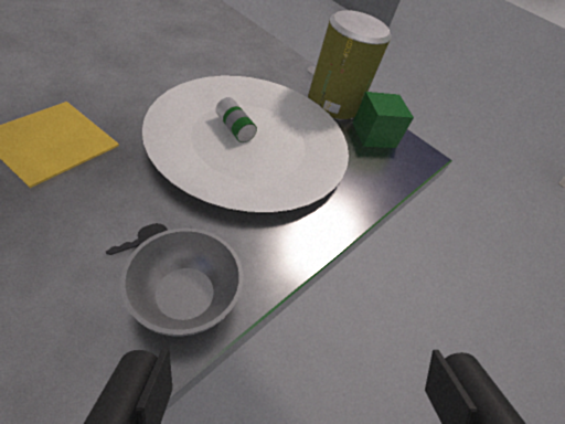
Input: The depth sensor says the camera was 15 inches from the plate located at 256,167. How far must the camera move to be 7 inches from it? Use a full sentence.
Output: It works out to 8 inches.
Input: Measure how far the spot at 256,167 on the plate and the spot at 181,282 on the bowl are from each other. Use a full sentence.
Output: Between the spot at 256,167 on the plate and the spot at 181,282 on the bowl, the distance is 6.1 inches.
